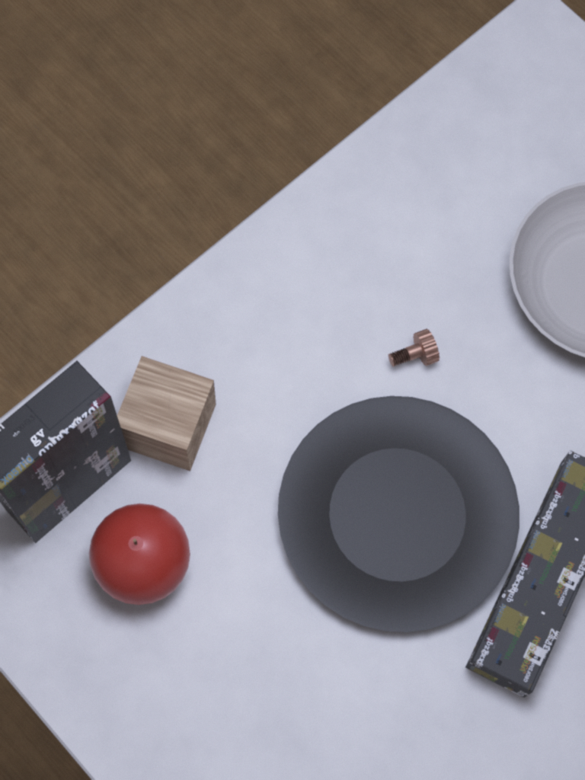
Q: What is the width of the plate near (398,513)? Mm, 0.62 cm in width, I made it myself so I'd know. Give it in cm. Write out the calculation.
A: 0.62 cm can't be right, so I'll go by the picture.
Depth ~ 108.6 cm
Opposite edges: (278, 514), (519, 514)
Size in the image = 519 - 278 = 241 px
Focal length ~ 1380 px
Actual size = depth * size in the image / focal length = 108.6 * 241 / 1380 = 19.0 cm
